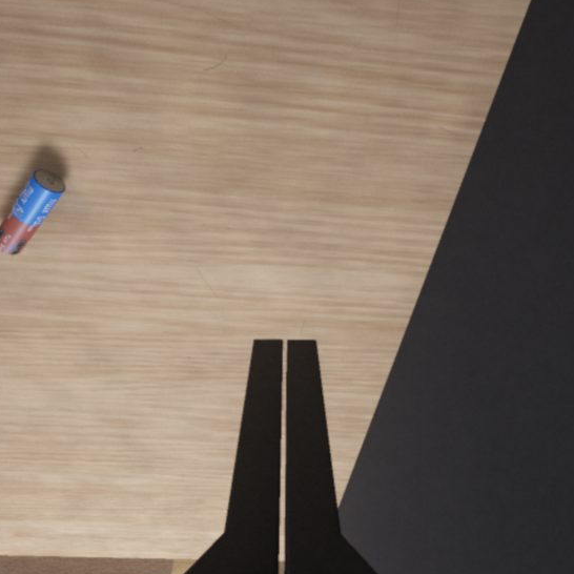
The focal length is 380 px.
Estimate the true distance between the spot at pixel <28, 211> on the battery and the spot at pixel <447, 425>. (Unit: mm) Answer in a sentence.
In the real scene, the spot at pixel <28, 211> on the battery and the spot at pixel <447, 425> are separated by 297 millimeters, point to point.
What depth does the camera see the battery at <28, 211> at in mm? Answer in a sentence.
In camera coordinates, the battery at <28, 211> has a depth of 235 millimeters.
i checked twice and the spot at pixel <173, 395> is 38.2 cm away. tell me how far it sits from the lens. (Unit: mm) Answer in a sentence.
In camera coordinates, the spot at pixel <173, 395> has a depth of 382 millimeters.
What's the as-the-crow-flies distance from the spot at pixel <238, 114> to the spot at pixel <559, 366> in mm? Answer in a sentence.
A string stretched from the spot at pixel <238, 114> to the spot at pixel <559, 366> would measure 202 millimeters.
